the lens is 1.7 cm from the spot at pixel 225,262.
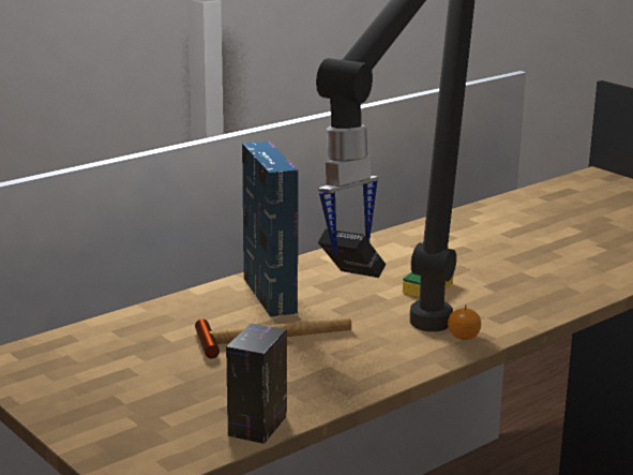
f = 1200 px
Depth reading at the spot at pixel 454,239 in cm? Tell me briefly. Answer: That's 266 cm.
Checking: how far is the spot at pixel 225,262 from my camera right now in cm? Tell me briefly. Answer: Roughly 279 cm. The 1.7 cm figure must have the wrong number or unit.
